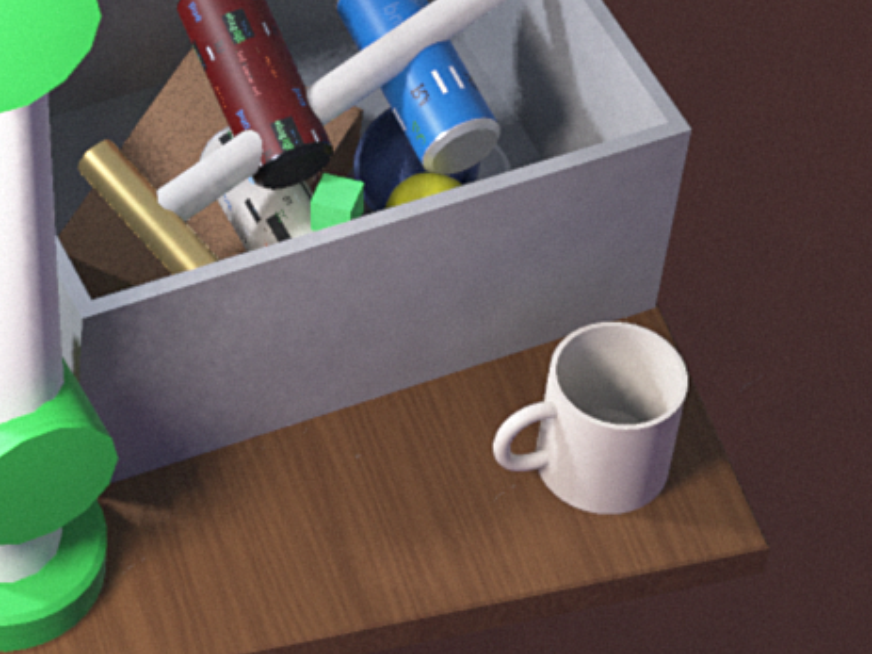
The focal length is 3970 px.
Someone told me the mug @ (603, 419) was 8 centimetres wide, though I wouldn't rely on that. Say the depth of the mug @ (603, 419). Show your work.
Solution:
Real size ≈ 8.5 cm
Edge pixels: (549, 383), (670, 452)
Size in the image = sqrt((670 - 549)^2 + (452 - 383)^2) = 139 px
Depth = focal length * real size / size in the image = 3970 * 8.5 / 139 = 242.8 cm
